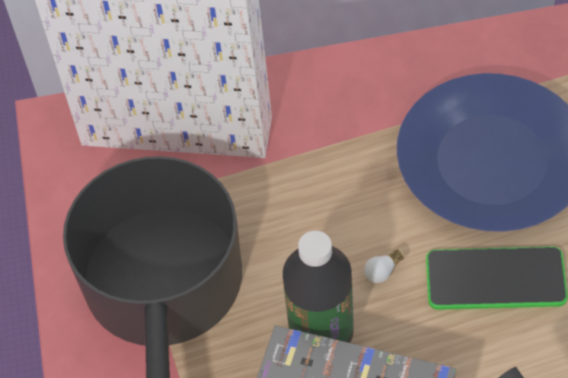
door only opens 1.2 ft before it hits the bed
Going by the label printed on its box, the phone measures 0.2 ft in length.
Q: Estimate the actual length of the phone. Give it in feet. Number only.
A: 0.2
